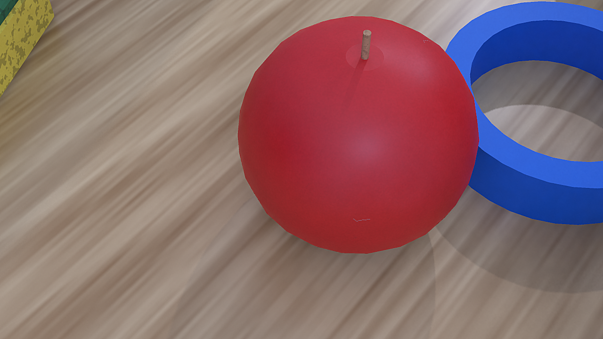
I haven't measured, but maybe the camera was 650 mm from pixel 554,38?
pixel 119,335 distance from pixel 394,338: 95 mm.
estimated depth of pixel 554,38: 342 mm.
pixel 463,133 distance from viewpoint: 250 mm.
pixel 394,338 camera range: 272 mm.
